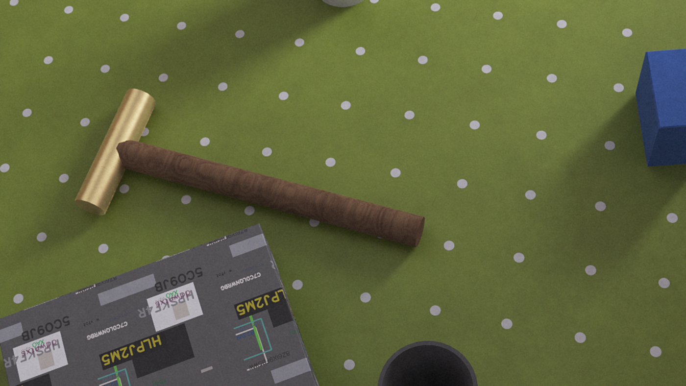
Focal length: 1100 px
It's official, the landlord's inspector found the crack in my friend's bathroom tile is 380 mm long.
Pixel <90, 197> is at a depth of 905 mm.
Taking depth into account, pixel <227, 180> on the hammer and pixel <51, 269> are 163 mm apart.
